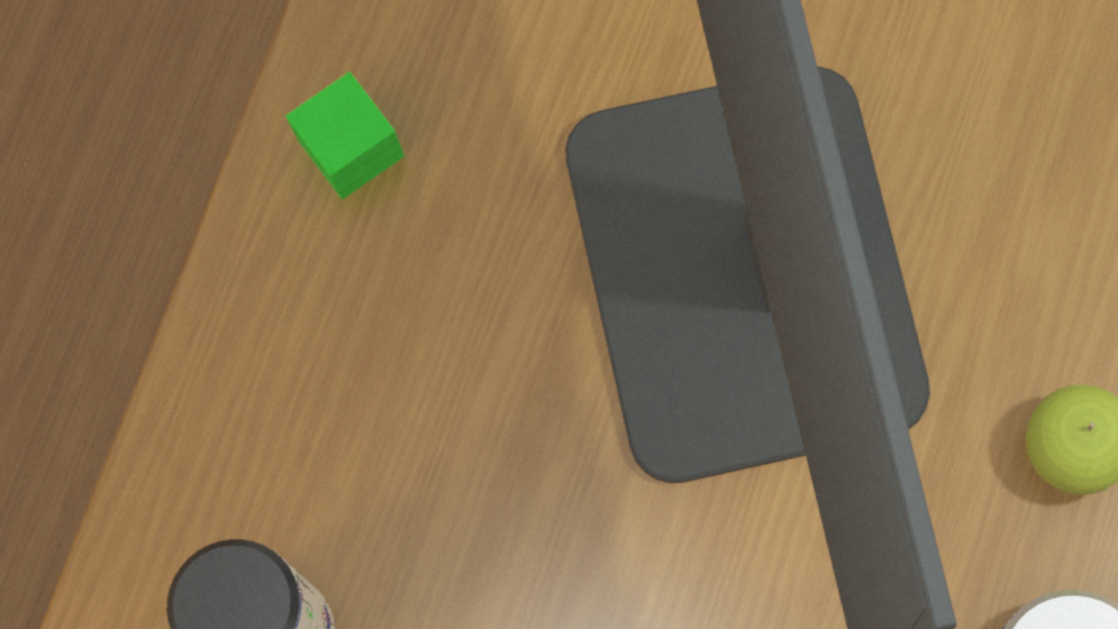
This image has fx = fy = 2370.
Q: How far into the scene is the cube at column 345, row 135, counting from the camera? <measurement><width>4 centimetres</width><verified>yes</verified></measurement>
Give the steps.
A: True size = 4.0 cm, as given
Edges: (312, 158), (380, 111)
Size in pixels = sqrt((380 - 312)**2 + (158 - 111)**2) = 83 px
Distance = focal length * true size / size in pixels = 2370 * 4.0 / 83 = 114.2 cm
